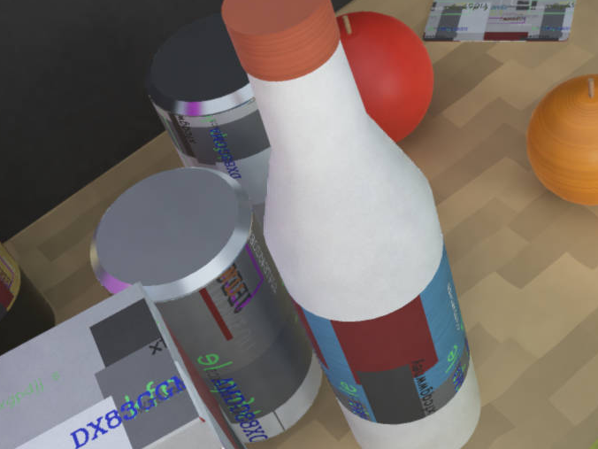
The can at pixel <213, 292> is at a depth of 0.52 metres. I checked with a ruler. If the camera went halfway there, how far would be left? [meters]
That would be 0.26 metres.
